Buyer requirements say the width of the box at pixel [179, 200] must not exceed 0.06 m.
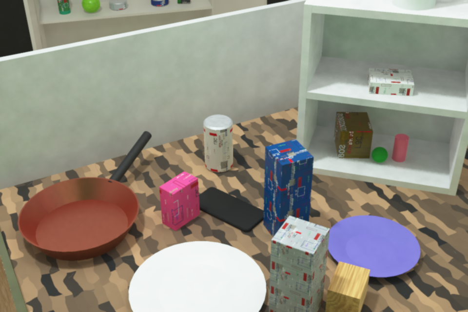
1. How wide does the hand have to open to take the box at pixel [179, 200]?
Roughly 0.08 m.
